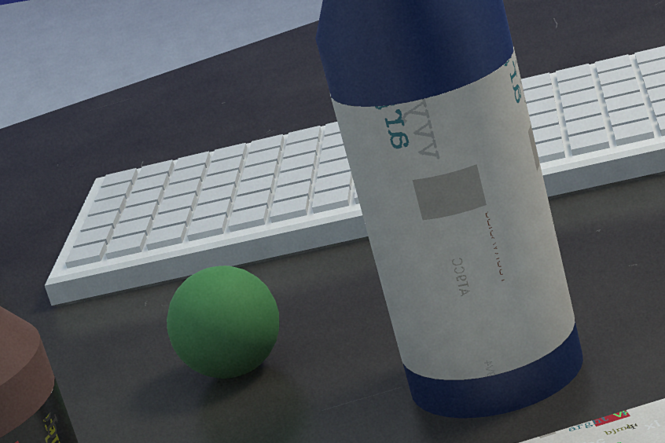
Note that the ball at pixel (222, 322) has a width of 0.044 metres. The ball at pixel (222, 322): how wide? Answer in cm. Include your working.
Actual size = 4.4 cm (from the question)
So the width is 4.4 cm.
